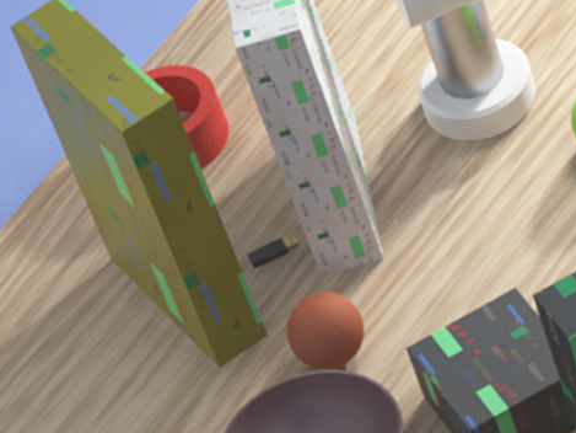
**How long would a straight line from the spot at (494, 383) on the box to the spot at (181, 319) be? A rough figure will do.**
~0.3 m.

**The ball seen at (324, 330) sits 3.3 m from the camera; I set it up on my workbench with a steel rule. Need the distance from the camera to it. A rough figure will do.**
3.3 m.

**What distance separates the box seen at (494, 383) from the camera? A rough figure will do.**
~3.2 m.

